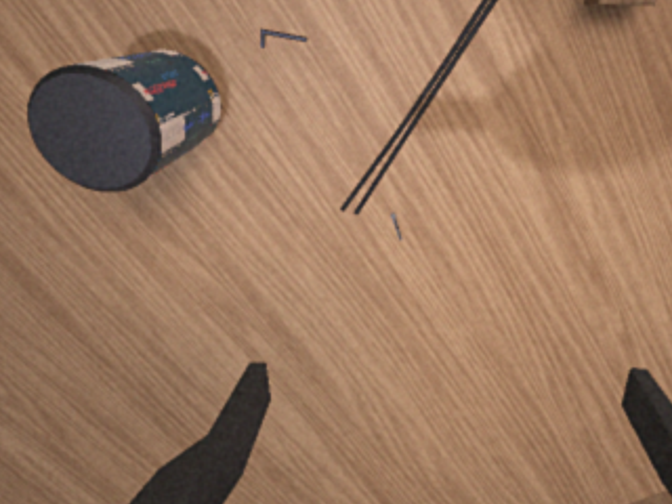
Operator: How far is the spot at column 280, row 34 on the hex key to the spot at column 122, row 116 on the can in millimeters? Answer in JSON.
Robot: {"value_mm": 132}
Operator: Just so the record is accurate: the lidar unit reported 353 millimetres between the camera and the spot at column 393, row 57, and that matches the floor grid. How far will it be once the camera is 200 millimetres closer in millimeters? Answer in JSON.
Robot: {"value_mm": 153}
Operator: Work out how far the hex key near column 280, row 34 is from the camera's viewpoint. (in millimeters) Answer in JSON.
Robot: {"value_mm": 354}
